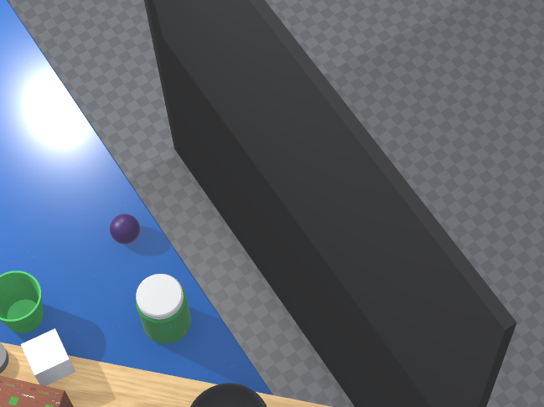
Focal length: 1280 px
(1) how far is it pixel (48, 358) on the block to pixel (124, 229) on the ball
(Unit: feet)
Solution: 0.8 feet
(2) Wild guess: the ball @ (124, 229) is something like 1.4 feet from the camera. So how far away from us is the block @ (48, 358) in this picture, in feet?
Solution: 6.3 feet
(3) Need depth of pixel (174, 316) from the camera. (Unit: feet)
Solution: 6.3 feet
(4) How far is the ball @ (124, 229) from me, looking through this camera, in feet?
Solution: 6.7 feet
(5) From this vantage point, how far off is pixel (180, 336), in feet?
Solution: 6.5 feet
